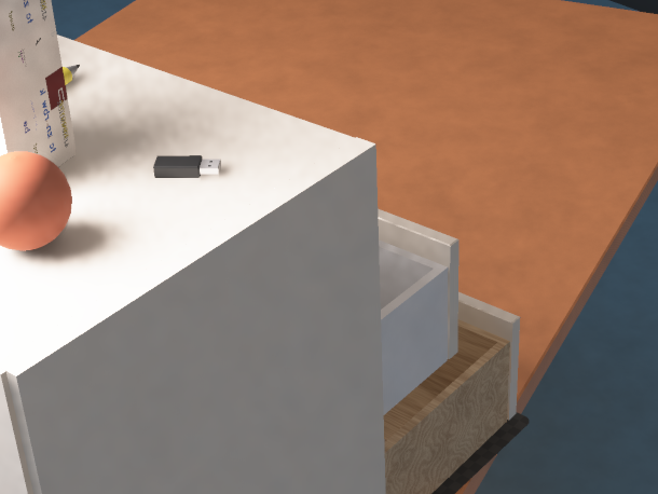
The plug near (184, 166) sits 82.3 centimetres from the camera.
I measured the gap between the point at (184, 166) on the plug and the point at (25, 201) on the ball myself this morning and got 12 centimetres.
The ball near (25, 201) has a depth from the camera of 70.5 centimetres.
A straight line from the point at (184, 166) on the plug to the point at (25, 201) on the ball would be 12 centimetres long.
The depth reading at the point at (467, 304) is 114.4 centimetres.
